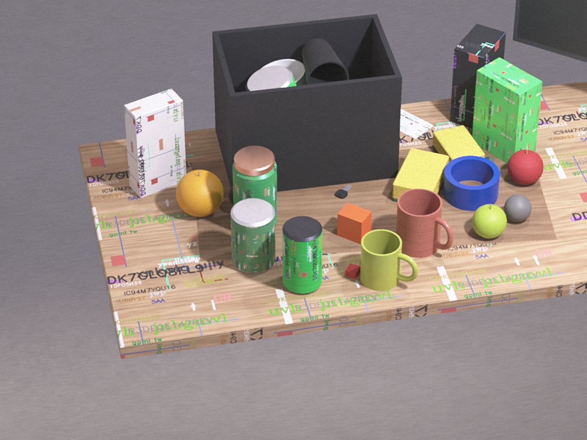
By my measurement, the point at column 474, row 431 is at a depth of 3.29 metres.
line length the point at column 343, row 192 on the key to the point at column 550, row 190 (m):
0.29
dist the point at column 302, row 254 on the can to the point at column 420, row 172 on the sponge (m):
0.28
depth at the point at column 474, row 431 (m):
3.29
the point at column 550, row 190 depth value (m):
2.76
